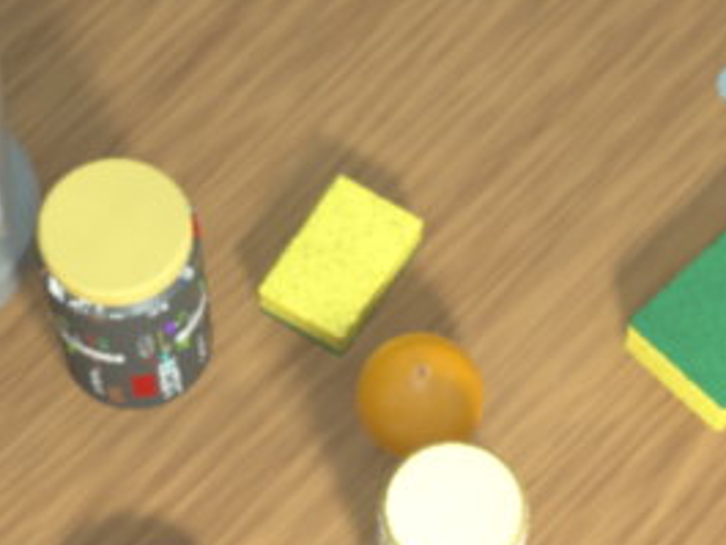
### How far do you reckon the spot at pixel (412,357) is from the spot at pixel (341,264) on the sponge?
~0.3ft

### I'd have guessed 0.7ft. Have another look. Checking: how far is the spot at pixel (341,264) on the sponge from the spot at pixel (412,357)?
~0.3ft

